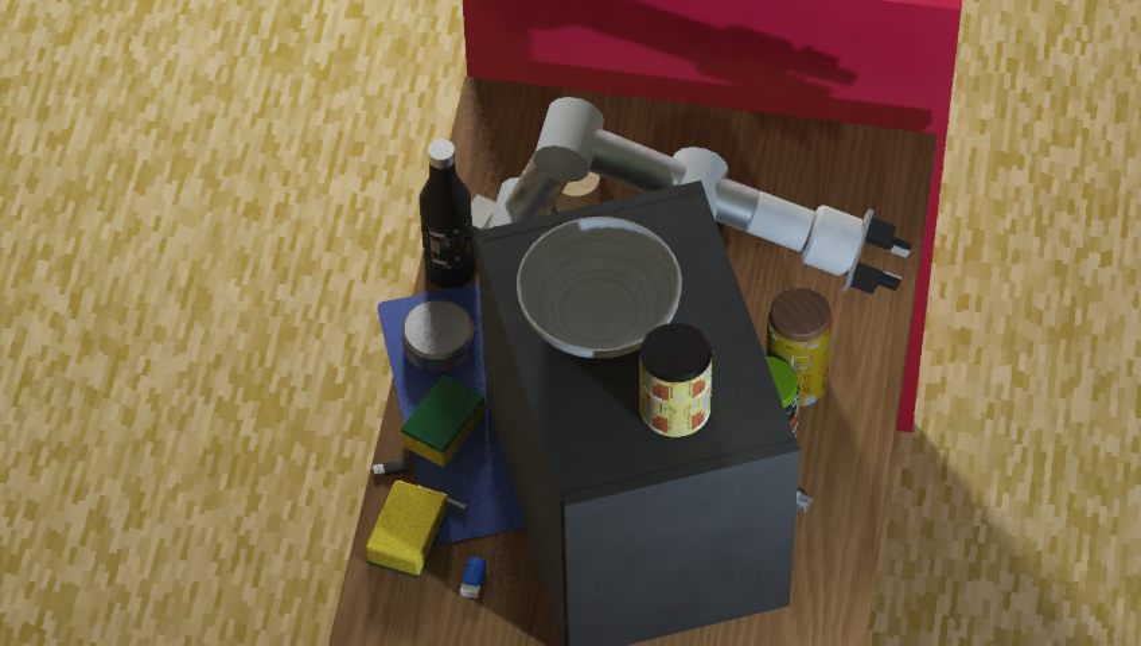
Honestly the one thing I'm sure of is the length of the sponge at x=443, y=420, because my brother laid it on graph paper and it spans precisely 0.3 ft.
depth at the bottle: 12.8 ft
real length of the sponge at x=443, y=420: 0.3 ft
